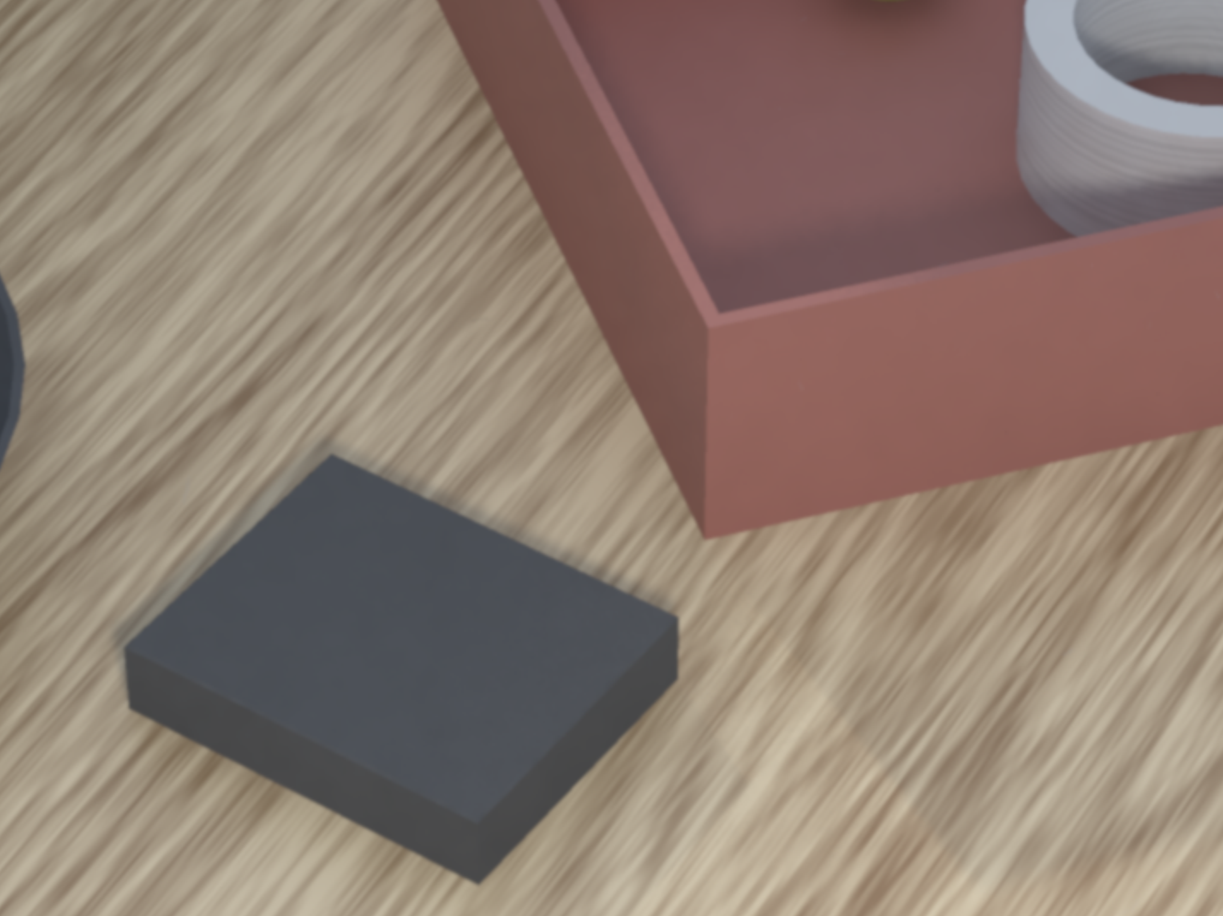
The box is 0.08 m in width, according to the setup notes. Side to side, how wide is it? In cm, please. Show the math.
Actual size = 8.0 cm (given)
No estimate is needed, so the answer is 8.0 cm.
